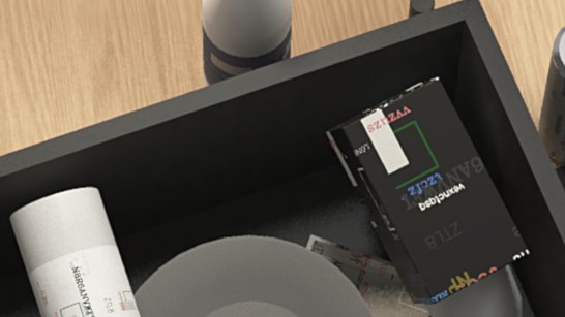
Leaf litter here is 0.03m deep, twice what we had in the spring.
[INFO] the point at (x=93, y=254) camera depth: 2.35m
